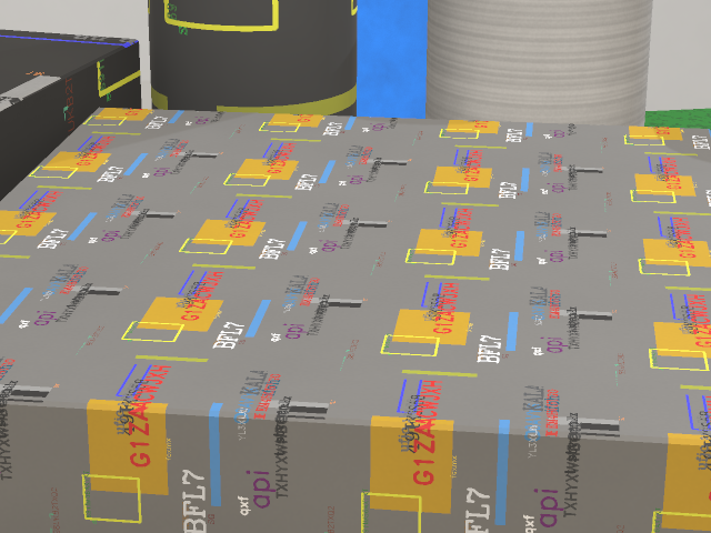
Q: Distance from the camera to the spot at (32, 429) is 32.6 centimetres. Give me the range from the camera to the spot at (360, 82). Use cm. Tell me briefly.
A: 201.2 centimeters.
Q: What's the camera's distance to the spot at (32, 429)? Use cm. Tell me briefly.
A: 32.6 centimeters, going by the figure you gave.
